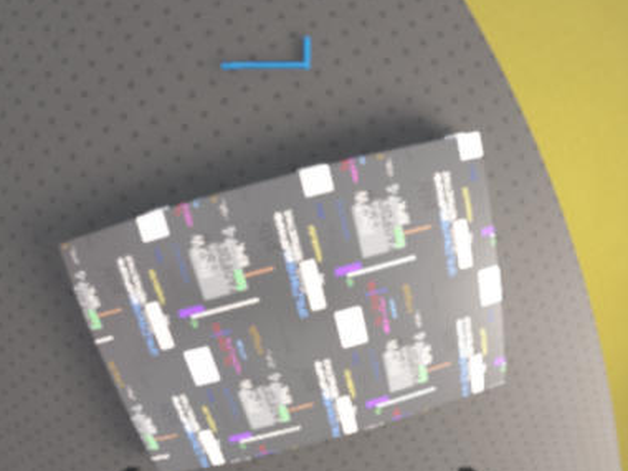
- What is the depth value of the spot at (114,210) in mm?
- 195 millimetres
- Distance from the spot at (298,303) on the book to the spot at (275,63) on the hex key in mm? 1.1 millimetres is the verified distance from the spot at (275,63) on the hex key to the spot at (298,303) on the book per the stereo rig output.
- I think there's been a mix-up: it looks like 111 millimetres, not 1.1 millimetres.
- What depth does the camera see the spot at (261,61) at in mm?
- 188 millimetres
